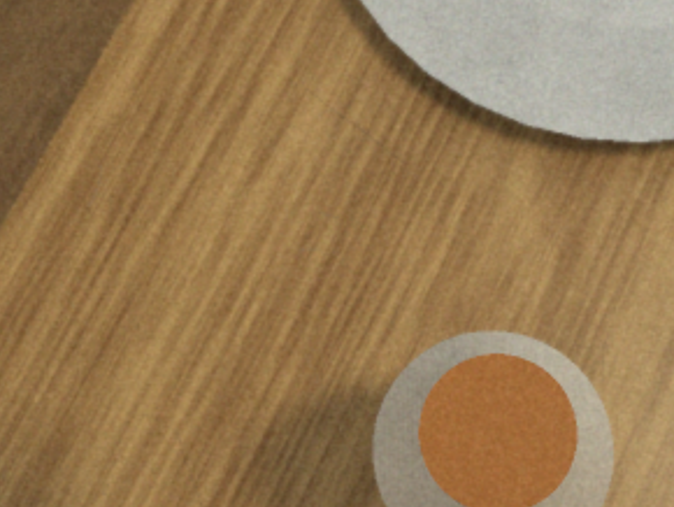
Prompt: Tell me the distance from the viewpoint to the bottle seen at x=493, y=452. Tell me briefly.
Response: Looks like 20.1 cm.

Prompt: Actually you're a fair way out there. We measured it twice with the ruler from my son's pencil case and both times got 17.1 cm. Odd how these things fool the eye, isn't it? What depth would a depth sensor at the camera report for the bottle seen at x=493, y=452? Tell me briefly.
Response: 17.1 cm, as you mentioned.

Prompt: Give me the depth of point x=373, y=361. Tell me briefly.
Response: 32.7 cm from the camera.

